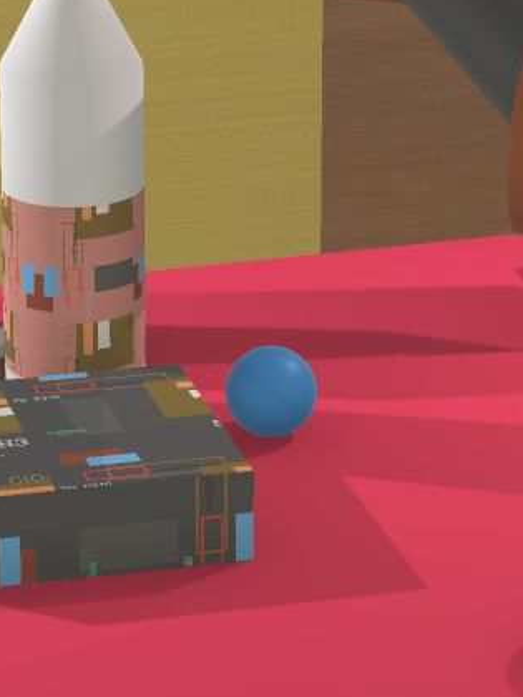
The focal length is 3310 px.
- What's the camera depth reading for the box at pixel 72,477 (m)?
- Around 1.86 m
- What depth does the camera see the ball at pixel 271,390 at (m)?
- Around 2.03 m
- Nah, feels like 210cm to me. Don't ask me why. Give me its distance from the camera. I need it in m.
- Around 2.03 m
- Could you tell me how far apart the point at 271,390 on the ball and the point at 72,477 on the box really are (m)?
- Around 0.21 m
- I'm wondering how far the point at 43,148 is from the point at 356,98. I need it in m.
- Around 2.98 m
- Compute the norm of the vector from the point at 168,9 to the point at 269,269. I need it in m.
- Around 1.55 m
